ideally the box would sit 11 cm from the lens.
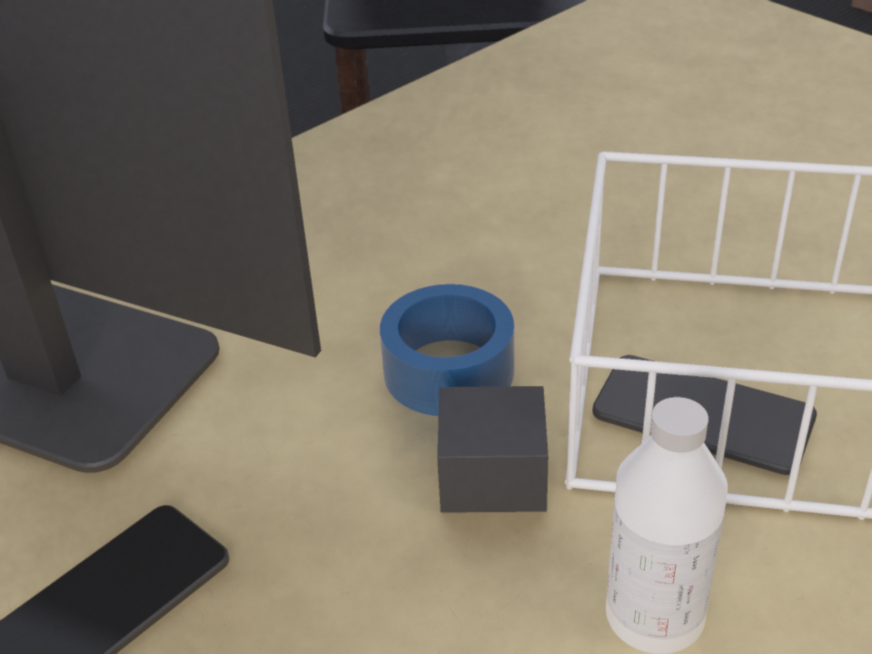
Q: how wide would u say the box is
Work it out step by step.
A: Depth ≈ 78.4 cm
Endpoints: (438, 449), (547, 448)
Apparent span = √((547 - 438)² + (449 - 448)²) = 109 px
Focal length ≈ 1160 px
True span = depth · apparent span / focal length = 78.4 · 109 / 1160 = 7.4 cm
